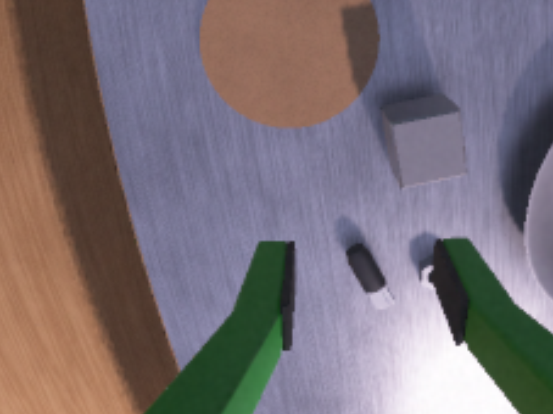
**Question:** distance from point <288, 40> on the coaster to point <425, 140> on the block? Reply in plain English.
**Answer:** Measured in 3D, the distance from point <288, 40> on the coaster to point <425, 140> on the block is 0.087 m.

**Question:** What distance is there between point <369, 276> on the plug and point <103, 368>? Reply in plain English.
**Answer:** A straight line from point <369, 276> on the plug to point <103, 368> would be 0.796 m long.

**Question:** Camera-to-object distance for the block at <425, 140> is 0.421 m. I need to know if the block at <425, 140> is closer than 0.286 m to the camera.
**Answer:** no

